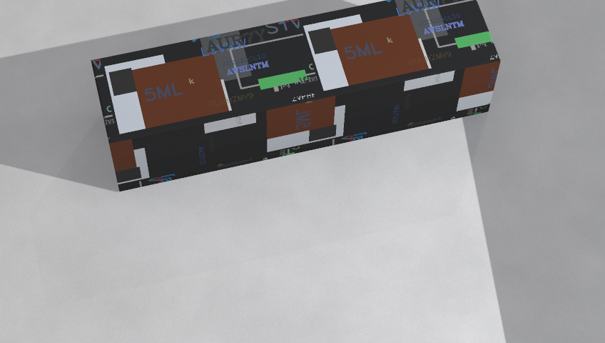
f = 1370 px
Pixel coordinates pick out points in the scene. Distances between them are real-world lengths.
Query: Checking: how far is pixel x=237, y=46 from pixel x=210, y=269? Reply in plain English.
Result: Measured in 3D, the distance from pixel x=237, y=46 to pixel x=210, y=269 is 99 mm.
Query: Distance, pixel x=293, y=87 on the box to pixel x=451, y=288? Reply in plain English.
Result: The vector from pixel x=293, y=87 on the box to pixel x=451, y=288 has a length of 111 mm.
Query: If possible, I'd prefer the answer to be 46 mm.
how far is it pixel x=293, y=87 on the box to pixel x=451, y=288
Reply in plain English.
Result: As the crow flies, pixel x=293, y=87 on the box to pixel x=451, y=288 is 111 mm.
